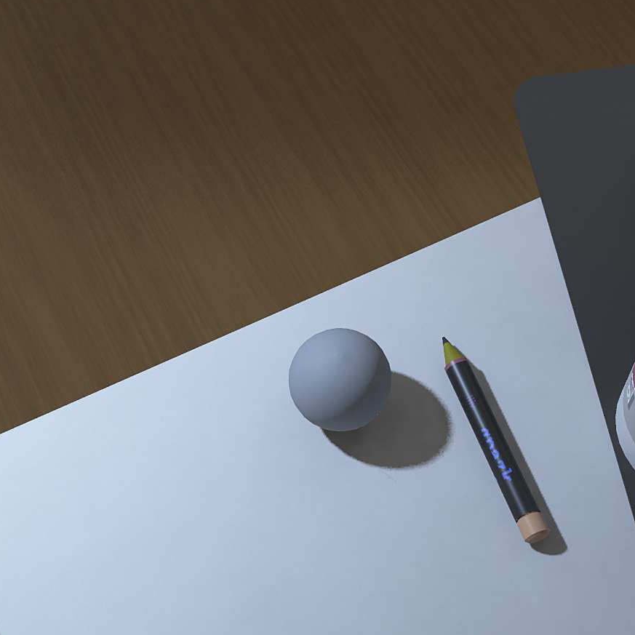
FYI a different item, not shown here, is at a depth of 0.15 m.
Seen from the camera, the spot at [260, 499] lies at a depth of 0.472 m.
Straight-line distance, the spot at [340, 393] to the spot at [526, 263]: 0.117 m.
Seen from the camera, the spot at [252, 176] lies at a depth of 1.467 m.
